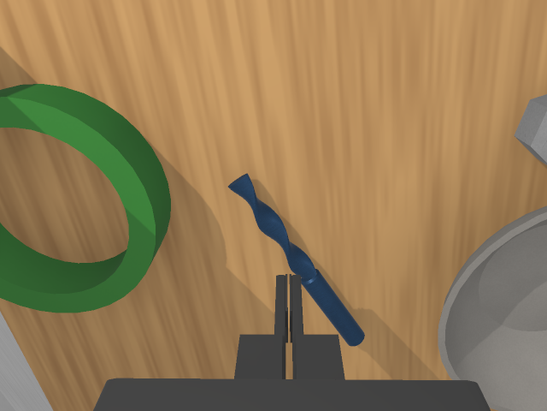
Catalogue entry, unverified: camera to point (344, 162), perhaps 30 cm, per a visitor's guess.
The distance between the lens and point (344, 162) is 18 cm.
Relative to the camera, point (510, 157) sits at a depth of 18 cm.
